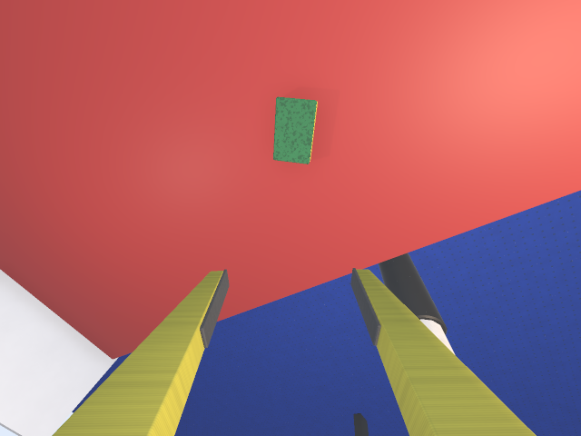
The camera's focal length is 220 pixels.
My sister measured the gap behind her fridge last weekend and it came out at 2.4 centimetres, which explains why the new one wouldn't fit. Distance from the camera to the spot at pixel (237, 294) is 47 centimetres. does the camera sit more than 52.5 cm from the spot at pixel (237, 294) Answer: No.
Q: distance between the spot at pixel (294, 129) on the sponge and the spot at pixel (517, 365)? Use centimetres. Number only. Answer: 174.2
